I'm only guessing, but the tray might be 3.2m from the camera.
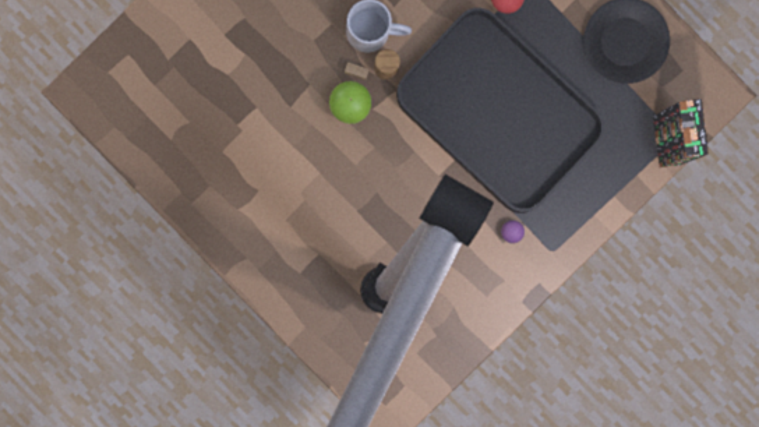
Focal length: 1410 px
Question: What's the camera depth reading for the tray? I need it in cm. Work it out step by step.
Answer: True size ≈ 32.3 cm
Edge pixels: (431, 46), (568, 175)
Apparent size = √((568 − 431)² + (175 − 46)²) = 188 px
Depth = focal length × true size / apparent size = 1410 × 32.3 / 188 = 242.2 cm
